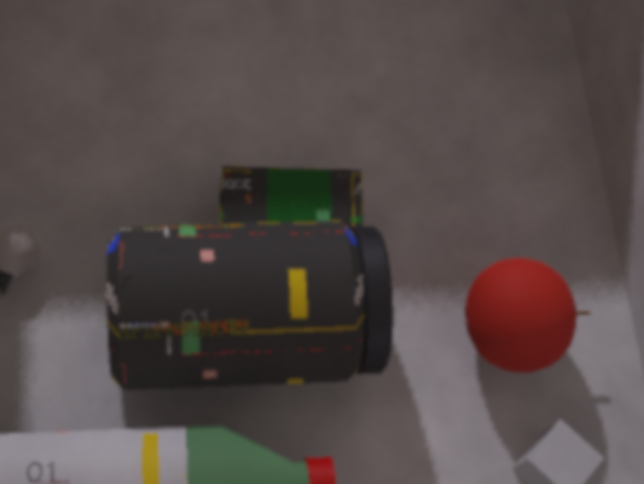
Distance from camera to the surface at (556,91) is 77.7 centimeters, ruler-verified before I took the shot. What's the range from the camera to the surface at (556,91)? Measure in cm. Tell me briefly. Measured from the camera, the surface at (556,91) is 77.7 cm away.
